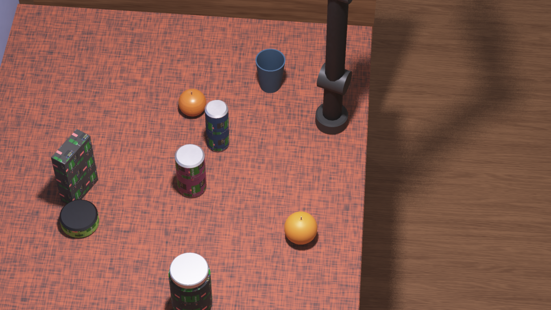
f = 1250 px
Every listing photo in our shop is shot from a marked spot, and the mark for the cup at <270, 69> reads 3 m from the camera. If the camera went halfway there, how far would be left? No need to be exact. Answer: 1.5 m.
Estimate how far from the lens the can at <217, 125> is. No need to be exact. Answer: Around 2.8 m.
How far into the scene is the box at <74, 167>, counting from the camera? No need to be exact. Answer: Around 2.7 m.
